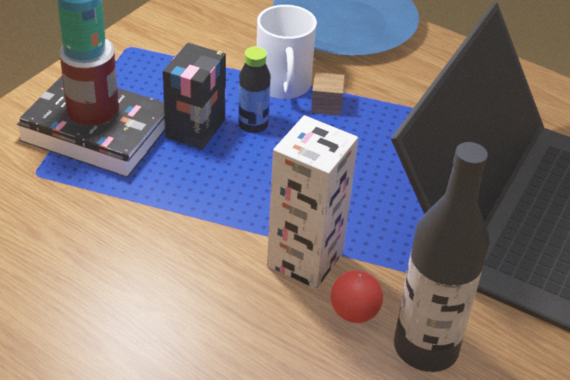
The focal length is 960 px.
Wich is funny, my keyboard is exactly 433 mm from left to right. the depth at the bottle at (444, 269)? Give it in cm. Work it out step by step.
Physical span ≈ 7.4 cm
Endpoints: (412, 247), (483, 266)
Apparent span = √((483 - 412)² + (266 - 247)²) = 73 px
Distance from the camera = focal length × physical span / apparent span = 960 × 7.4 / 73 = 97.3 cm
